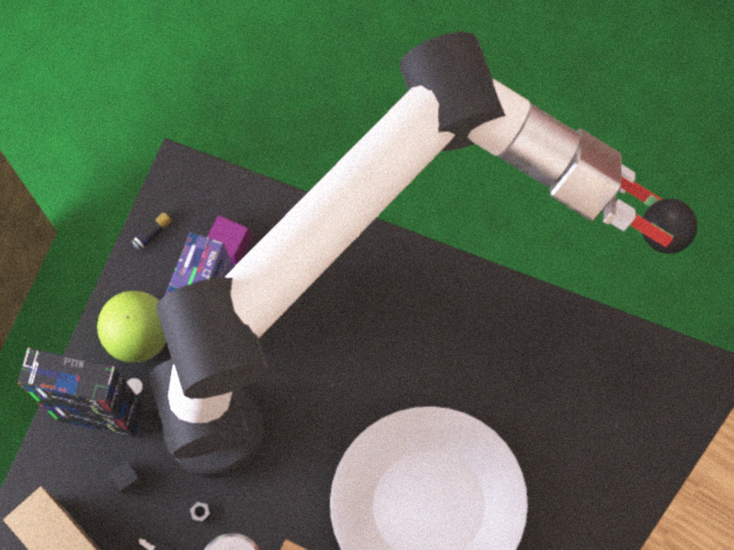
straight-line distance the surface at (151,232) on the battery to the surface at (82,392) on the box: 1 ft
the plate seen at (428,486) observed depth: 7 ft
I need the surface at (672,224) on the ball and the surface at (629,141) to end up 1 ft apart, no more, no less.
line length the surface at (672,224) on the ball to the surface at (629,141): 4 ft
